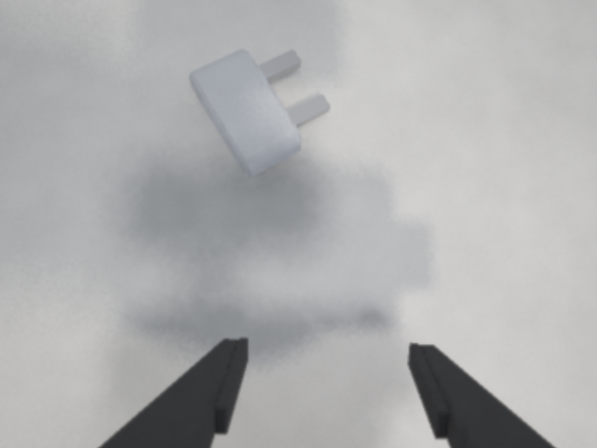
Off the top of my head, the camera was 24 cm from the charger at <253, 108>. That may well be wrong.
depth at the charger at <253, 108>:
16.1 cm
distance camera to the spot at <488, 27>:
19.5 cm
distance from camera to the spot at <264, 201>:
17 cm
